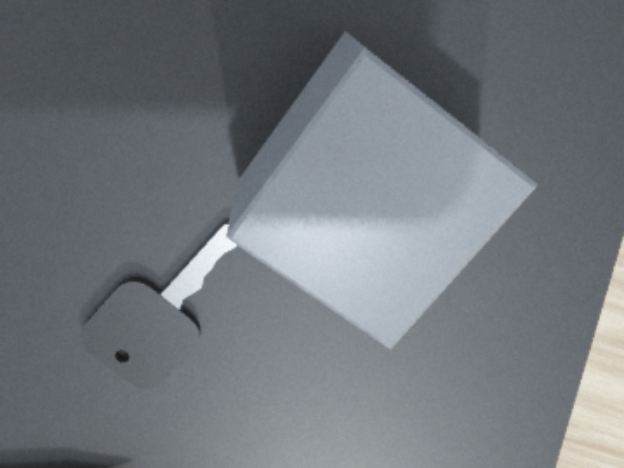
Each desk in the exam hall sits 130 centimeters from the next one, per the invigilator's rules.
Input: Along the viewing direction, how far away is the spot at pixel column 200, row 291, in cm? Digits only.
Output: 19.2
